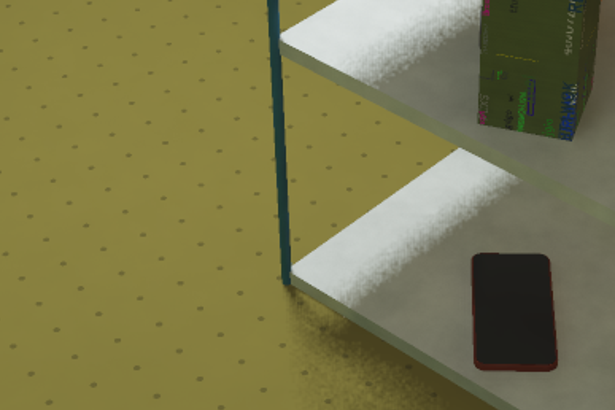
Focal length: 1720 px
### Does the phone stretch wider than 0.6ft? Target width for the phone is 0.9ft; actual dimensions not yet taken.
no

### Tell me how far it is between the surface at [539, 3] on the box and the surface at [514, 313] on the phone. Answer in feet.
That's roughly 1.2ft.

